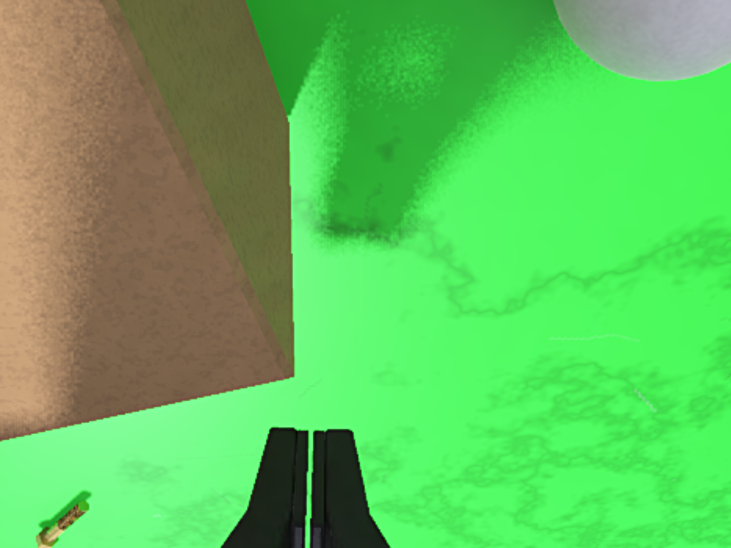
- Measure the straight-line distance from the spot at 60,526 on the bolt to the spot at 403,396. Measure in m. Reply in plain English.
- Approximately 0.09 metres.
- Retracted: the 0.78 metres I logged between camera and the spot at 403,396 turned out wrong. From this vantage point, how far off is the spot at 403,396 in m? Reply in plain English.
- Maybe 0.168 metres.
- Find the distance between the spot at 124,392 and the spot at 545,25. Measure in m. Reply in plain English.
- I'd say 0.077 metres.
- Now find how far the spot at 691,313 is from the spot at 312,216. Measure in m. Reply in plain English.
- That's roughly 0.08 metres.
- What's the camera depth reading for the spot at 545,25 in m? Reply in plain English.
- Estimated at 0.112 metres.
